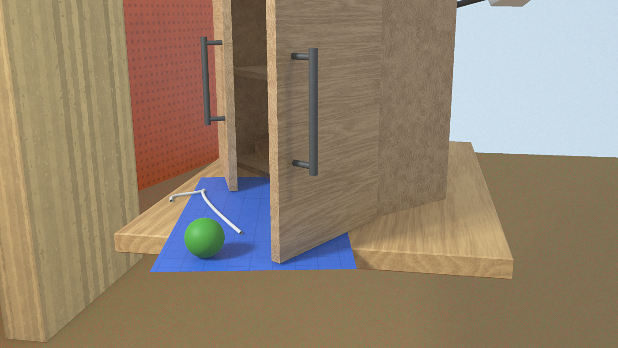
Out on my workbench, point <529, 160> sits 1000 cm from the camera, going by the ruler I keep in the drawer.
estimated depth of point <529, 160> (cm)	1000
